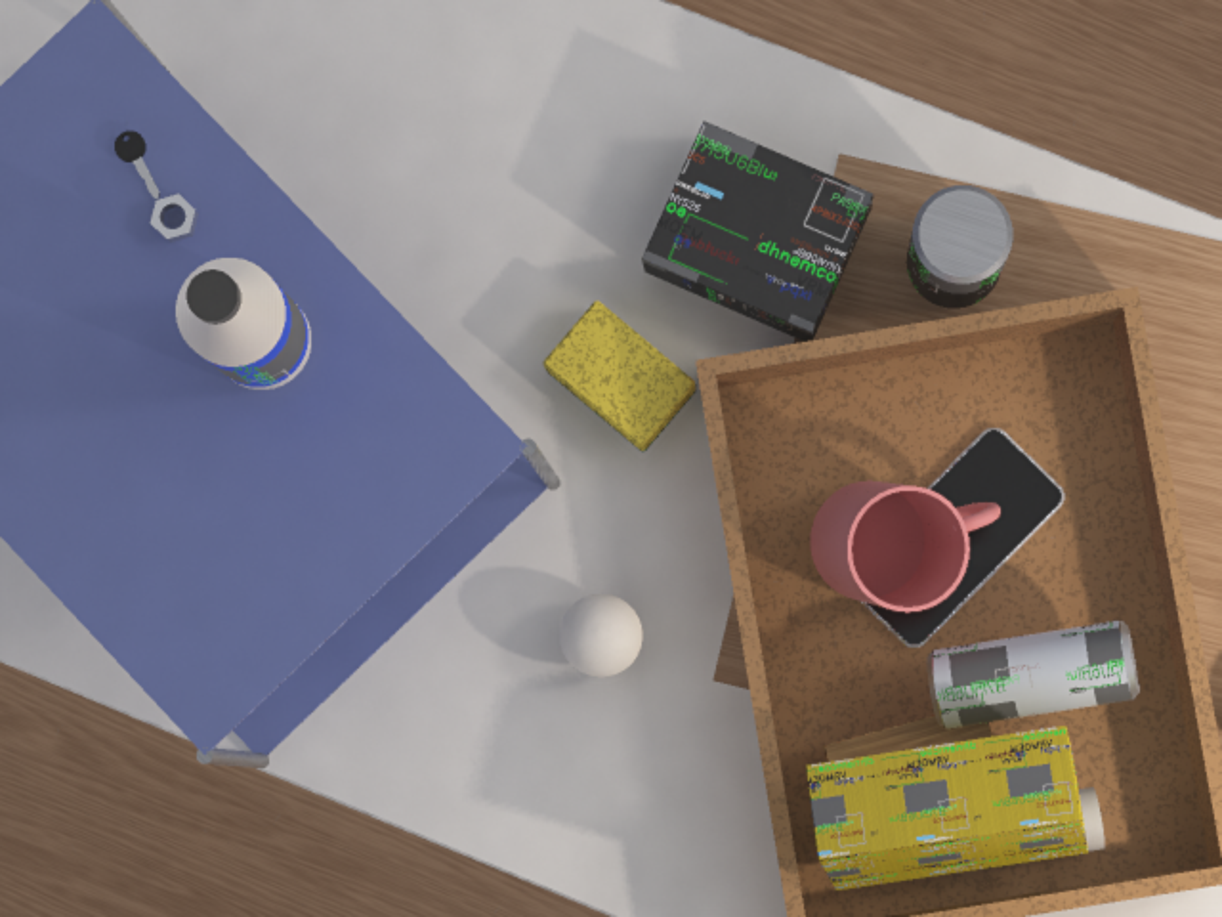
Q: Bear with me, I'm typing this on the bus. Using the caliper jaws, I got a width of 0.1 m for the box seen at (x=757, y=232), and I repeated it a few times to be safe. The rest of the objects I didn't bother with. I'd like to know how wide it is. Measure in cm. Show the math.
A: Physical size ≈ 10.0 cm (given)
So the width is 10.0 cm.
